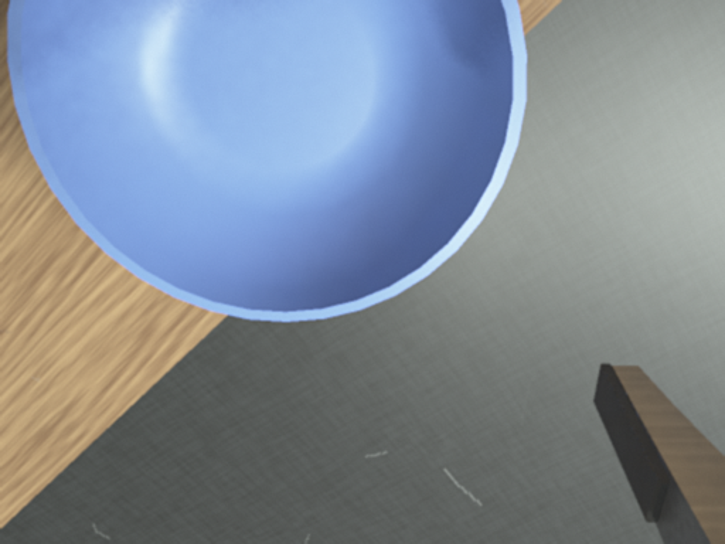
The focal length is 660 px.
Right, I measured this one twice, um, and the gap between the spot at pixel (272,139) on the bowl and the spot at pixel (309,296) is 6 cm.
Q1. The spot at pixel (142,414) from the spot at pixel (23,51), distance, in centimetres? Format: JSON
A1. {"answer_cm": 18}

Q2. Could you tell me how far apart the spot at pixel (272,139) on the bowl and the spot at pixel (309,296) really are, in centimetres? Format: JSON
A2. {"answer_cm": 6}

